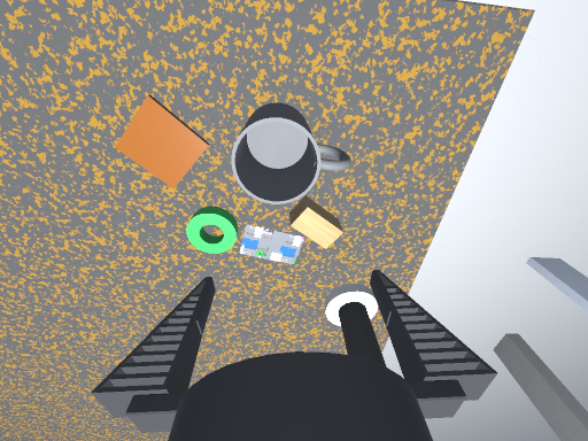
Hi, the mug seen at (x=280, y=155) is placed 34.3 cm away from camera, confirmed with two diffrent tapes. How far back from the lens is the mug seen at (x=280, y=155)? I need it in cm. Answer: From what you told me, 34.3 cm.
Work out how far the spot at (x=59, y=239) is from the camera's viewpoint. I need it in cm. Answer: 40.1 cm.
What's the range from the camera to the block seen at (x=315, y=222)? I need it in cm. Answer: The depth is 36.1 cm.
